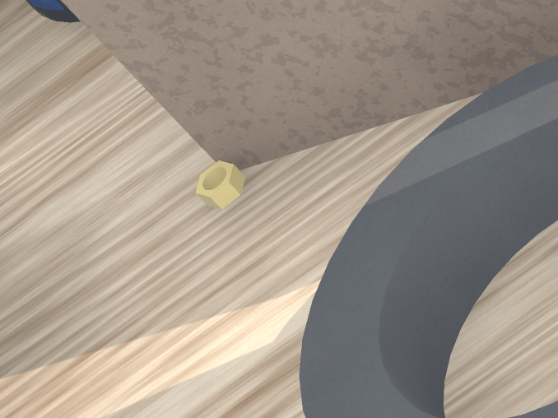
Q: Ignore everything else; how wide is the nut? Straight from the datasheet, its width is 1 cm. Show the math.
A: True size ~ 1.0 cm (as stated)
So the width is 1.0 cm.
